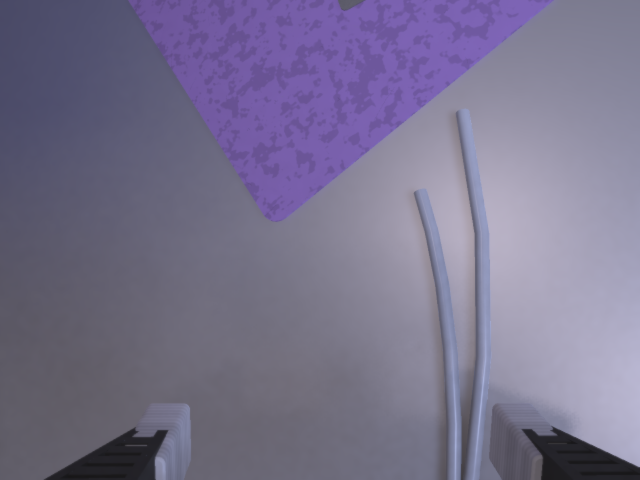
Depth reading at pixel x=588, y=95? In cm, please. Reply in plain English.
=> Pixel x=588, y=95 sits 22.5 cm from the camera.
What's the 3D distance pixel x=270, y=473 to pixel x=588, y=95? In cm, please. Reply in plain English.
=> Between pixel x=270, y=473 and pixel x=588, y=95, the distance is 21.9 cm.
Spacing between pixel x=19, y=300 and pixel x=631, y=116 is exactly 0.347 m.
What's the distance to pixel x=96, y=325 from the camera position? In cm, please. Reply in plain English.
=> The range from the camera to pixel x=96, y=325 is 30 cm.
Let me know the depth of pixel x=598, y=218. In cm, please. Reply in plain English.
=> The camera sees pixel x=598, y=218 at a depth of 21.3 cm.
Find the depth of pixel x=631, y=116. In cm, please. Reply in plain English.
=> The distance from the camera to pixel x=631, y=116 is 21.6 cm.
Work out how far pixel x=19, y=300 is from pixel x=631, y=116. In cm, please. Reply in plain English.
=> A straight line from pixel x=19, y=300 to pixel x=631, y=116 would be 34.7 cm long.
